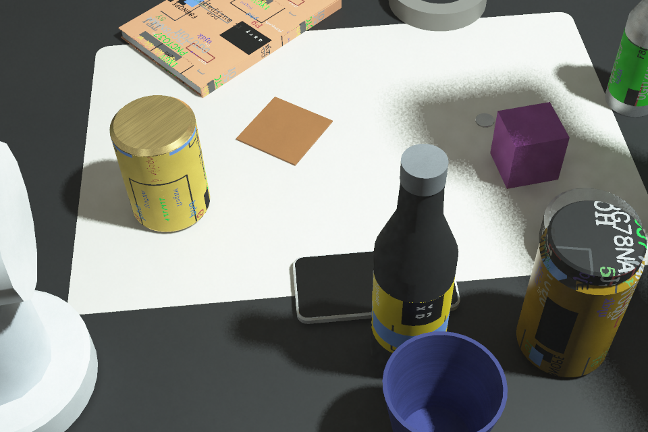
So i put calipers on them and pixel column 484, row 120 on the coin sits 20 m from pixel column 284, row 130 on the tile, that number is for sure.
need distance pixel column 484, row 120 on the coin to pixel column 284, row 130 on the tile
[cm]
I think there's been a mix-up: it looks like 20.5 cm, not 20 m.

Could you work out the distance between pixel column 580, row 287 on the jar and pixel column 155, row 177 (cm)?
roughly 36.2 cm

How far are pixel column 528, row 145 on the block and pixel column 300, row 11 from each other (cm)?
roughly 33.6 cm

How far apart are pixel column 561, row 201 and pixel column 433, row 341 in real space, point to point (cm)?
roughly 22.2 cm

